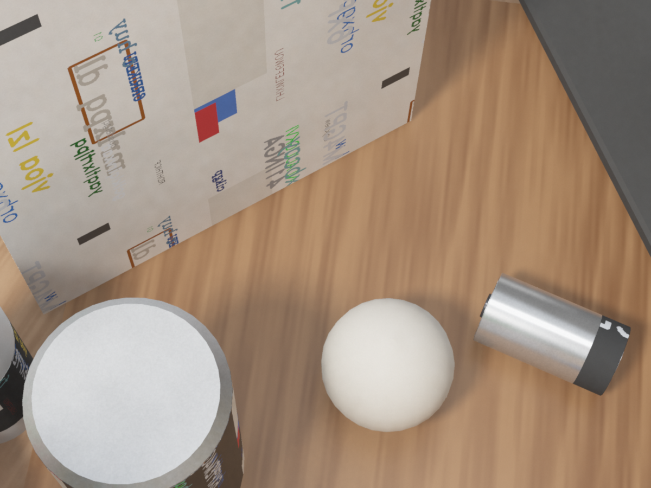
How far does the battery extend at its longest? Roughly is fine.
6 centimetres or so.
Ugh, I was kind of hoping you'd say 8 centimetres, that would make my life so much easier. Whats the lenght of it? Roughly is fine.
Somewhere around 6 centimetres.
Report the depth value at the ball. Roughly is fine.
Close to 49 centimetres.
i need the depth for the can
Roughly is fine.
Roughly 42 centimetres.
